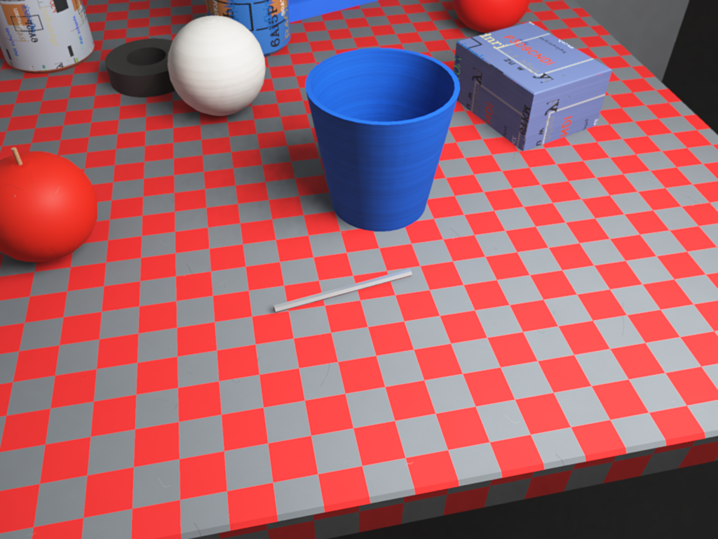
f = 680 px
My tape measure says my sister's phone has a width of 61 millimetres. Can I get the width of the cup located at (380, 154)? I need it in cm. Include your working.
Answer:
Distance ≈ 39.2 cm
Edge pixels: (312, 118), (440, 155)
Size in the image = √((440 - 312)² + (155 - 118)²) = 133 px
Actual size = distance × size in the image / focal length = 39.2 × 133 / 680 = 7.7 cm
